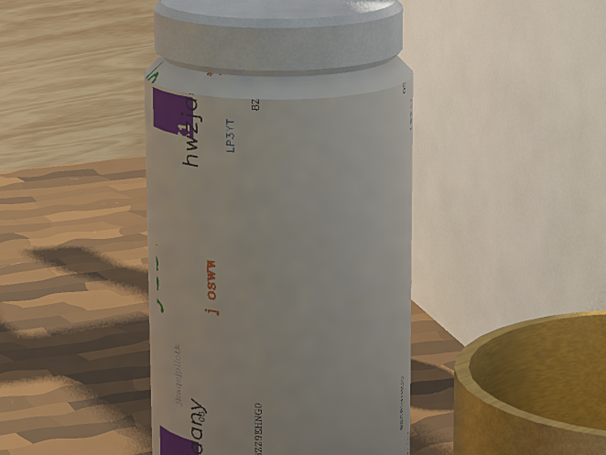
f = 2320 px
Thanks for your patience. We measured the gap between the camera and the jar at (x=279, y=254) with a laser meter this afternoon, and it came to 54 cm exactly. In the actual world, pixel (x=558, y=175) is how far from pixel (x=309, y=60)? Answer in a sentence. The vector from pixel (x=558, y=175) to pixel (x=309, y=60) has a length of 11.7 cm.
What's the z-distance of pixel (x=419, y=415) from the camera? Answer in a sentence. Relative to the camera, pixel (x=419, y=415) sits at a depth of 64.9 cm.
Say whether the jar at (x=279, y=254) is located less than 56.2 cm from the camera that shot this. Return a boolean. true
